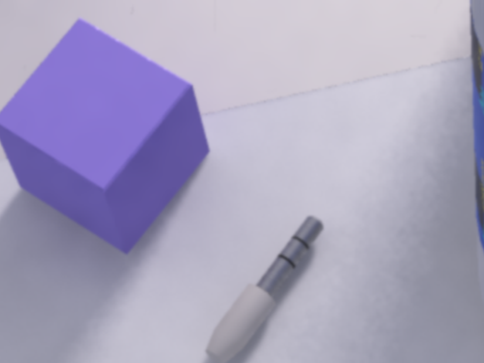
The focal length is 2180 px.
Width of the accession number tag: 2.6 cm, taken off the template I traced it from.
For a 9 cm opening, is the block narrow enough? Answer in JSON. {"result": true}
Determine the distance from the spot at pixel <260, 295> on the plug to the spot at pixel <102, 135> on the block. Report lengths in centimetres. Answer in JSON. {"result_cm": 7}
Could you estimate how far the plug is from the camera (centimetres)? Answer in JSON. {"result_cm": 66}
